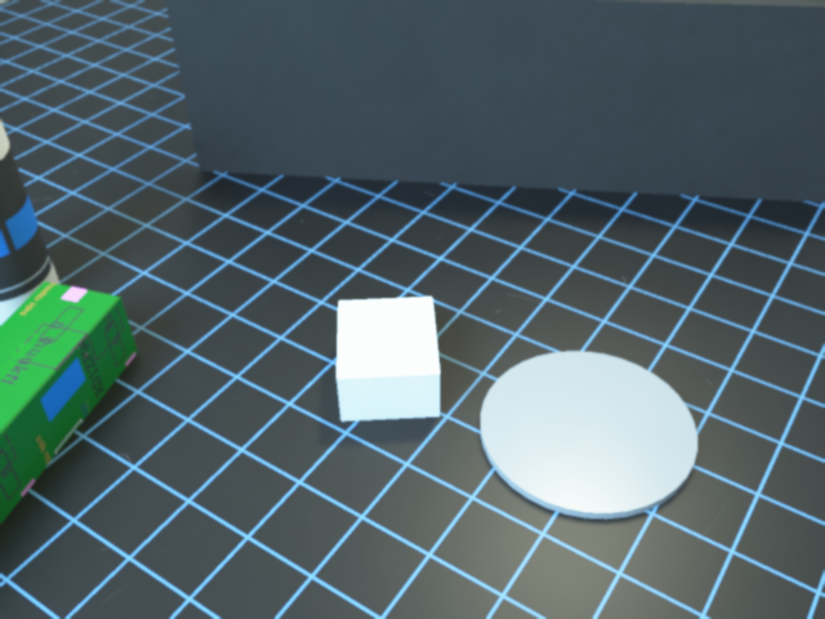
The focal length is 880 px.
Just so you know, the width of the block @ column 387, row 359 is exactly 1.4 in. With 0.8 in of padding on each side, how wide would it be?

3 in

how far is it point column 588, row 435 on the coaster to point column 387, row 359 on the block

3 in

